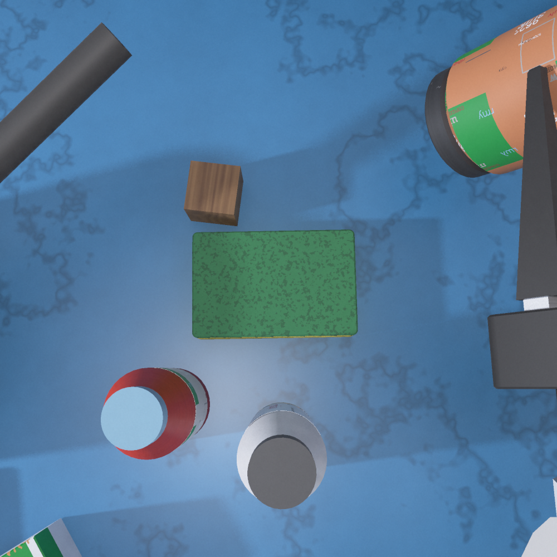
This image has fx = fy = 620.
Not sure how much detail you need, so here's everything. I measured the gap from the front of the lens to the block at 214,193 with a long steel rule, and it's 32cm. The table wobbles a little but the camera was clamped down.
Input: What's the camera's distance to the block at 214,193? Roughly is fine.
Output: 32cm
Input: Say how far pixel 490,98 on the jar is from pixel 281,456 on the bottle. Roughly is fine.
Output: 17cm
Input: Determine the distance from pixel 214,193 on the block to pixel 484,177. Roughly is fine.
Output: 15cm
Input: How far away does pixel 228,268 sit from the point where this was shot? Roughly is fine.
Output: 32cm
